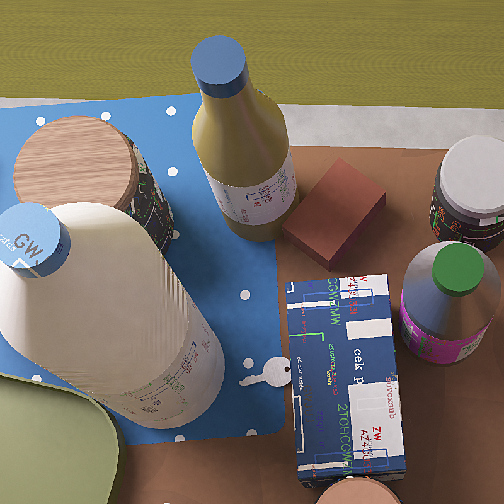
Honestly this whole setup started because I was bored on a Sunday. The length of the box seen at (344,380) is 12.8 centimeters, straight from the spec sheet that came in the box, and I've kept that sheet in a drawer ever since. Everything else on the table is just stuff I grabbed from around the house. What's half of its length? Going by the figure you gave, it's 6.4 centimeters.
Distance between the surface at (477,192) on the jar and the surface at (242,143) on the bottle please I get 16.5 centimeters.
